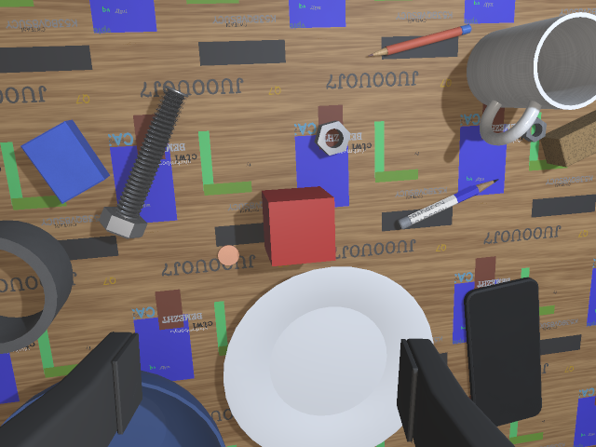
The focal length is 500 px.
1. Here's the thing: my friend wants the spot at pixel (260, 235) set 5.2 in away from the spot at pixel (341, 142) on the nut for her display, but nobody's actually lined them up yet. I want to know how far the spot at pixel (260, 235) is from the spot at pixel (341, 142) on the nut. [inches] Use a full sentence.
The segment joining the spot at pixel (341, 142) on the nut and the spot at pixel (260, 235) has a length of 4.2 in.
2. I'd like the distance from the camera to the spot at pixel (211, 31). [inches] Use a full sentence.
The camera depth at the spot at pixel (211, 31) is 15.7 in.
